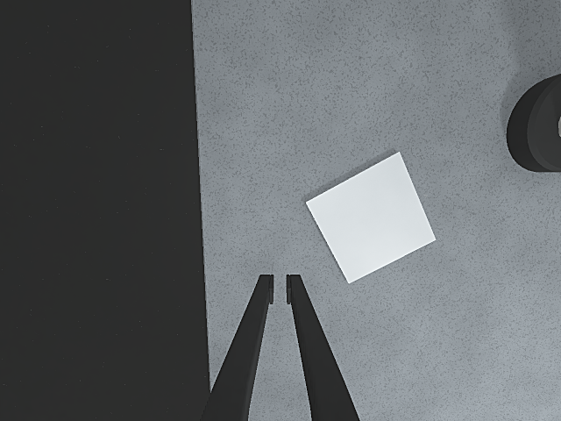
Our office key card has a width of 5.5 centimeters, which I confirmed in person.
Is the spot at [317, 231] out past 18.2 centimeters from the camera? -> Yes
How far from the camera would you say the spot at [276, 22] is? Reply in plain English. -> Measured from the camera, the spot at [276, 22] is 17.9 centimeters away.
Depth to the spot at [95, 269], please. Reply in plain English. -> The depth of the spot at [95, 269] is 85.1 centimeters.
